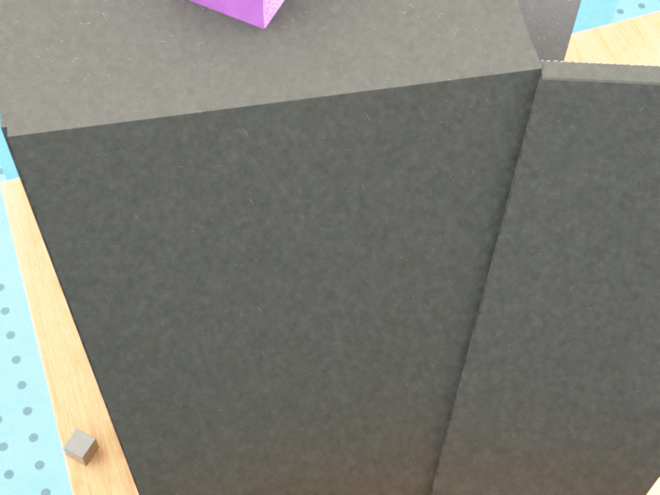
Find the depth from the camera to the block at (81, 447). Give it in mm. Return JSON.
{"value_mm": 1242}

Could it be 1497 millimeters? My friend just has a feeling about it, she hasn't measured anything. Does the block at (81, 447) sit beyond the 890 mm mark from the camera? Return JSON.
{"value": true}

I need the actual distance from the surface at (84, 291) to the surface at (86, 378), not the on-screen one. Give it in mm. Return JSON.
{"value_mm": 580}

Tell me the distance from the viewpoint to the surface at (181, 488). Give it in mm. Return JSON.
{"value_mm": 1094}

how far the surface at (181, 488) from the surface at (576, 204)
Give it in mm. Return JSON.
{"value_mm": 530}

